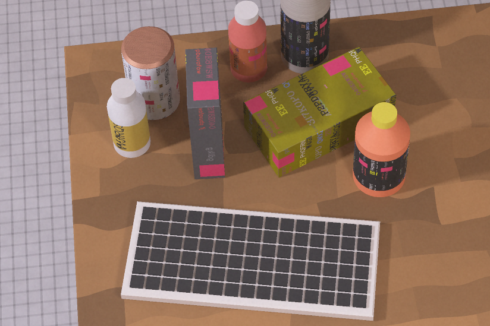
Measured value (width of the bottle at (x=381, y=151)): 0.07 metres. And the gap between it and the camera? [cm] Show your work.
Physical size ~ 7.0 cm (your figure)
Endpoints: (354, 147), (408, 151)
Size in pixels = sqrt((408 - 354)**2 + (151 - 147)**2) = 54 px
Focal length ~ 1510 px
Depth = focal length * physical size / size in pixels = 1510 * 7.0 / 54 = 195.7 cm
